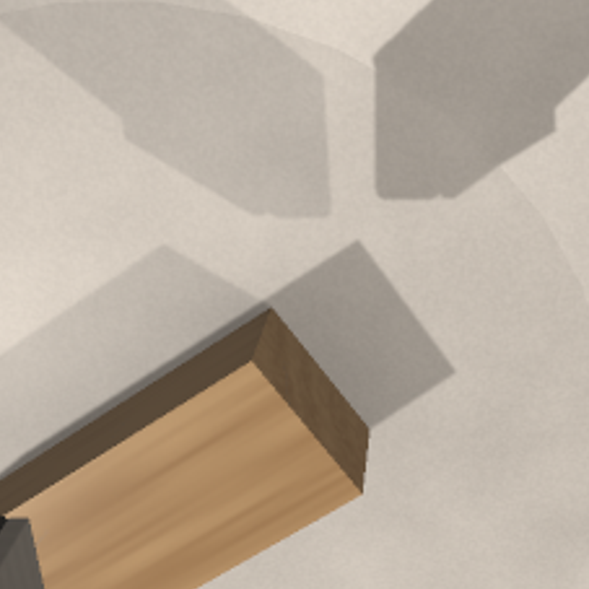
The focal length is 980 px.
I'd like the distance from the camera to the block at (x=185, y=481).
It's 5.9 inches away.
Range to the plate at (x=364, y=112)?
Depth: 5.7 inches.
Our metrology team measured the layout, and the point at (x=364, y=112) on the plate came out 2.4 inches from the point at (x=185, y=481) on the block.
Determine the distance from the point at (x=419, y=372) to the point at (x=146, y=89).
Straight line: 2.4 inches.
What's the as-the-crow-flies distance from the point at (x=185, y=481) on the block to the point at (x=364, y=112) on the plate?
It comes to 2.4 inches.
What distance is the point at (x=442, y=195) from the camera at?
5.8 inches.
